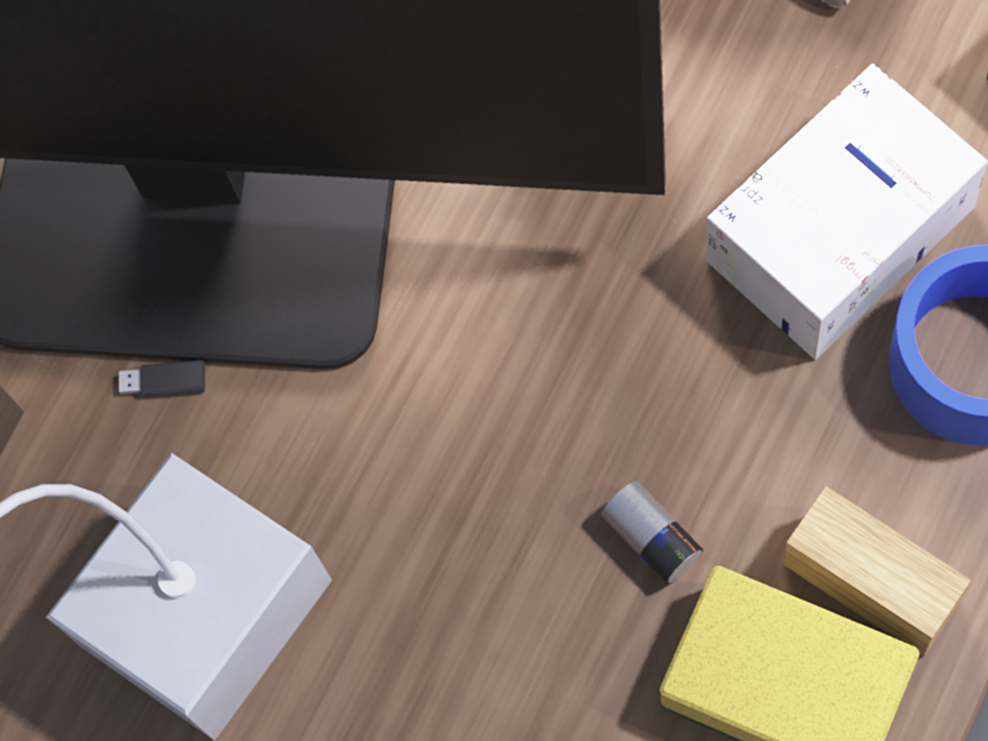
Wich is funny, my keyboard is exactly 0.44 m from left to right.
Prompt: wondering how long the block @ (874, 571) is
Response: 0.087 m.

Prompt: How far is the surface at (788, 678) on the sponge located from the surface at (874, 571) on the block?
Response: 0.069 m.

